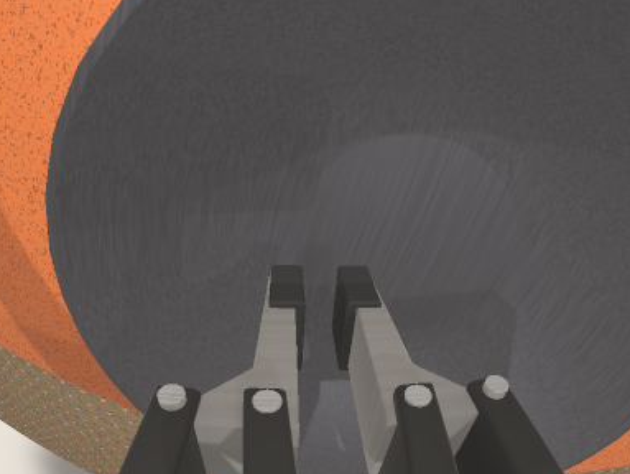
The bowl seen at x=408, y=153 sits 0.11 meters from the camera.
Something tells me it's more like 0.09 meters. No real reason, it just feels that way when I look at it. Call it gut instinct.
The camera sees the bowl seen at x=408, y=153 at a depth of 0.11 meters.
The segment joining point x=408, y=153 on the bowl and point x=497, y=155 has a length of 0.03 meters.
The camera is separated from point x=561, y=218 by 0.1 meters.
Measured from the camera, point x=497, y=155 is 0.1 meters away.
